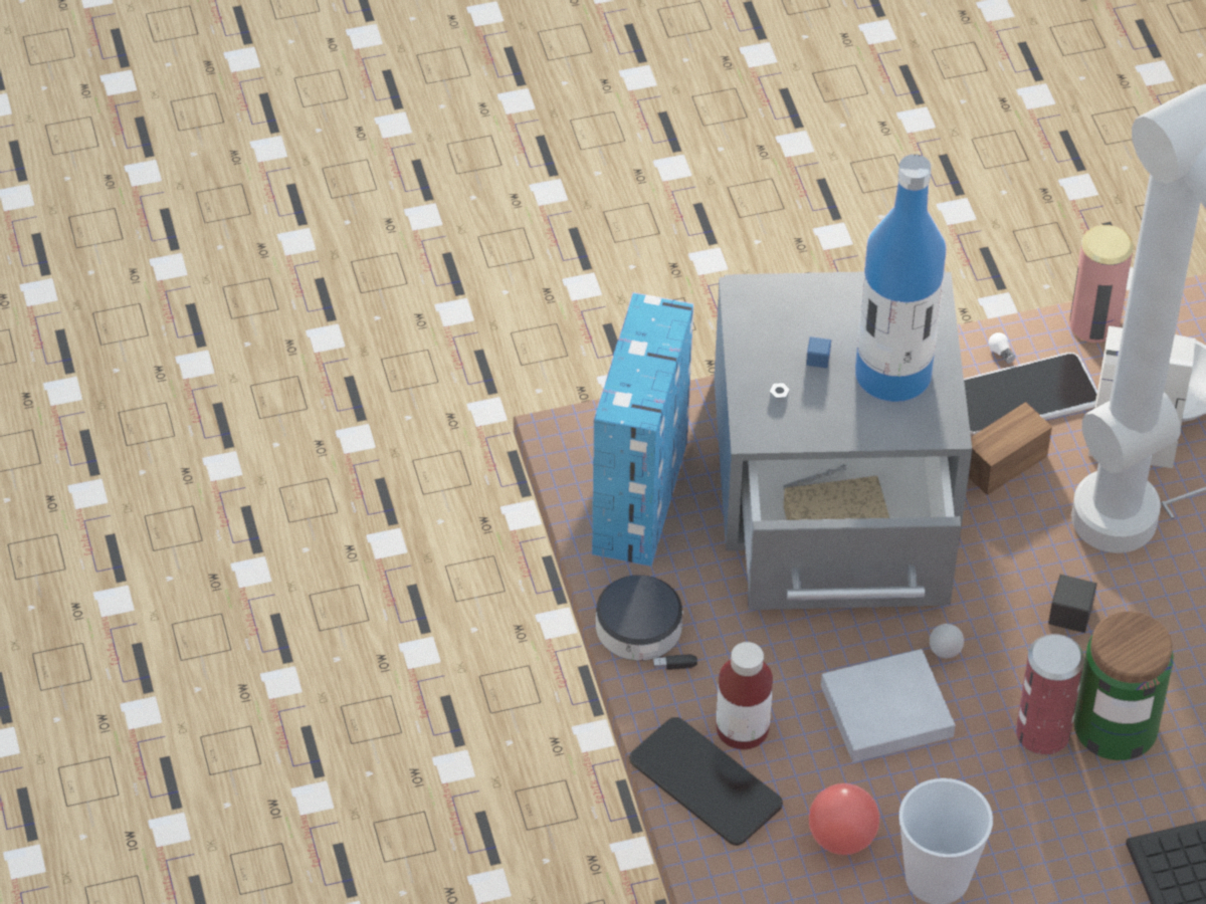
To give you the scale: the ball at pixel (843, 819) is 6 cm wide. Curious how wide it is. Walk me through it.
Real size = 6.0 cm (from the question)
No estimate is needed, so the answer is 6.0 cm.
